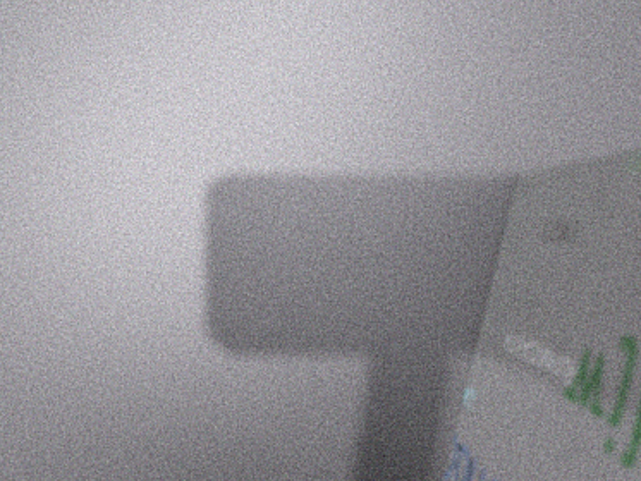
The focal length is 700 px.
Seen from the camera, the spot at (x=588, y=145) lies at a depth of 14 centimetres.
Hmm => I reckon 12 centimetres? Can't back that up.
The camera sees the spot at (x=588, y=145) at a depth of 14 centimetres.
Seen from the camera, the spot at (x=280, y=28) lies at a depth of 13 centimetres.
